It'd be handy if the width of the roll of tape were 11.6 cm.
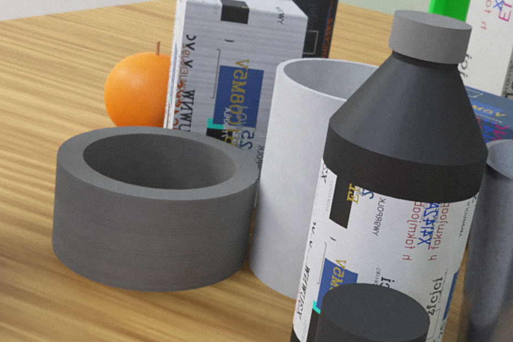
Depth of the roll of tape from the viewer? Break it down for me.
Real size ≈ 9.4 cm
Endpoints: (54, 203), (252, 215)
Size in the image = sqrt((252 - 54)^2 + (215 - 203)^2) = 198 px
Focal length ≈ 790 px
Distance = focal length * real size / size in the image = 790 * 9.4 / 198 = 37.5 cm
